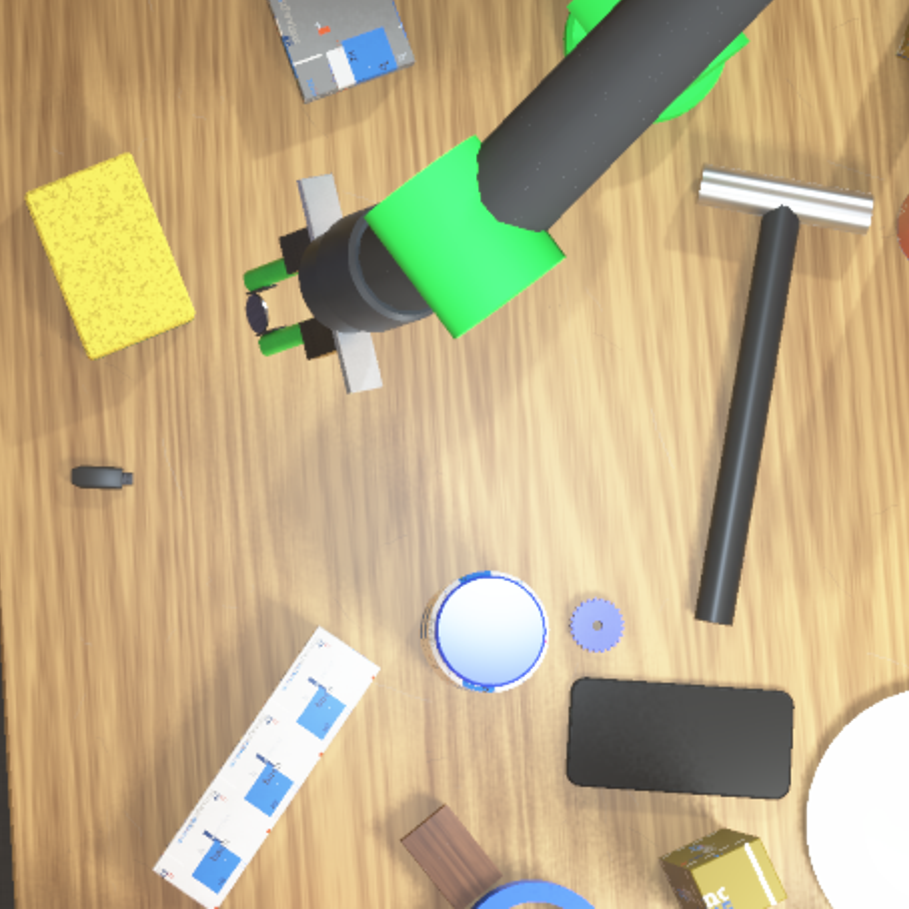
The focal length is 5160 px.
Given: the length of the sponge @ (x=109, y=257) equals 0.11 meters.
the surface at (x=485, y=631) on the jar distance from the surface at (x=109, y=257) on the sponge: 0.33 meters
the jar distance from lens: 3.01 meters
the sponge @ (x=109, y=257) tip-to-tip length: 0.11 meters
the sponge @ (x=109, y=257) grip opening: 0.07 meters
